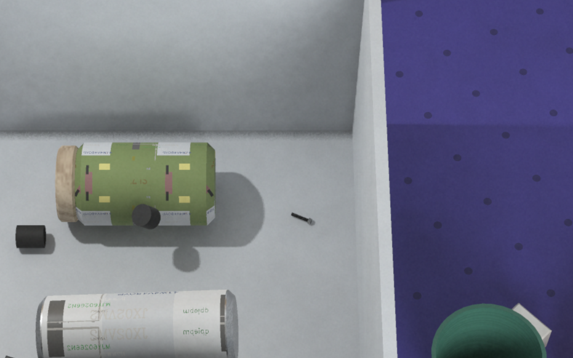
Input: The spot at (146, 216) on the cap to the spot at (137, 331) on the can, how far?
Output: Around 0.172 meters.
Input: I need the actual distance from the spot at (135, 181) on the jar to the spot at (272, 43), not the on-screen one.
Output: My estimate is 0.149 meters.
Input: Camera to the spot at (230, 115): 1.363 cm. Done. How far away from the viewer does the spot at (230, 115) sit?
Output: That 1.363 cm doesn't fit this picture. I'd estimate 1.363 meters.
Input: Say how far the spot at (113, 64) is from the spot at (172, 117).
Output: roughly 0.087 meters
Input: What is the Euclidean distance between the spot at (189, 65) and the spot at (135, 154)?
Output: Around 0.081 meters.
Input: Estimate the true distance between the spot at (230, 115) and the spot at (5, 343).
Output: approx 0.26 meters
